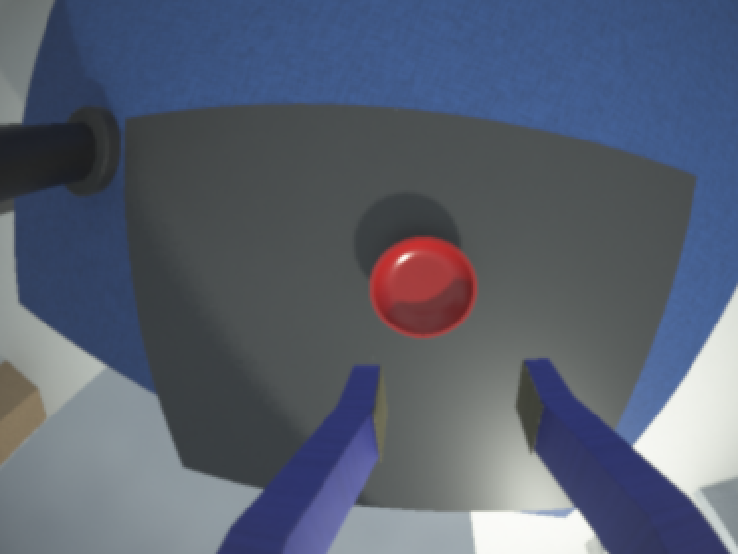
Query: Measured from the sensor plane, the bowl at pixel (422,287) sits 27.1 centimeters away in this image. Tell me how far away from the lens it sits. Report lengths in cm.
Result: 27.1 centimeters.
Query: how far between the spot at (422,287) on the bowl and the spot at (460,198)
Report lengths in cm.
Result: 7.2 centimeters.
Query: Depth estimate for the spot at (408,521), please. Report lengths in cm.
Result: 56.9 centimeters.
